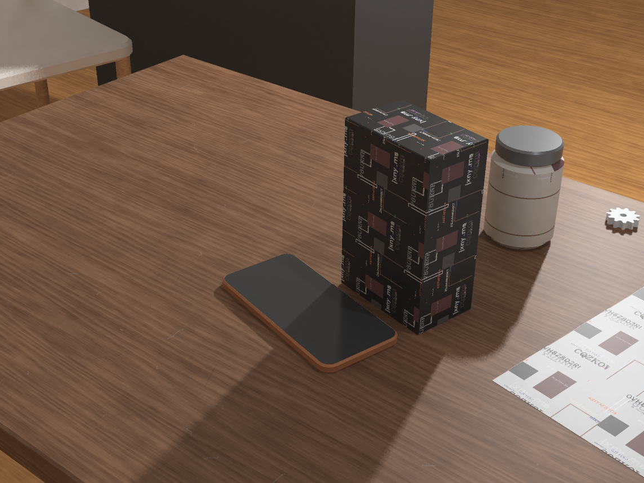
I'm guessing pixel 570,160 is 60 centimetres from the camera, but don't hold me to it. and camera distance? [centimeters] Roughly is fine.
247
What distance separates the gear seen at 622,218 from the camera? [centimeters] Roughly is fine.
96
